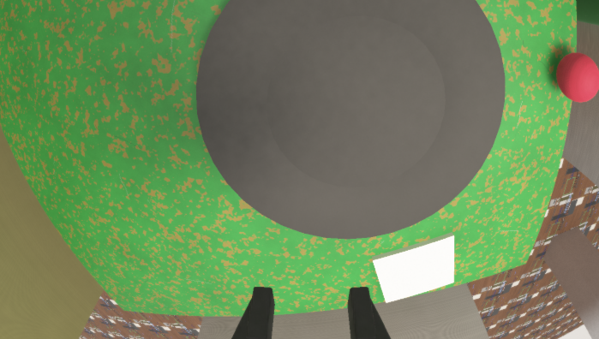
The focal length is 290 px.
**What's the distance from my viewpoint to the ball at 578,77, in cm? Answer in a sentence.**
The ball at 578,77 is at a depth of 14 cm.

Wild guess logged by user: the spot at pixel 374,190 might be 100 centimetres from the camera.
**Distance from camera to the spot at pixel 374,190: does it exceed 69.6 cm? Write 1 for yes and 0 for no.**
0

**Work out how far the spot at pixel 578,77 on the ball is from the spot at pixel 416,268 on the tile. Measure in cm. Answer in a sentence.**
The segment joining the spot at pixel 578,77 on the ball and the spot at pixel 416,268 on the tile has a length of 24.8 cm.

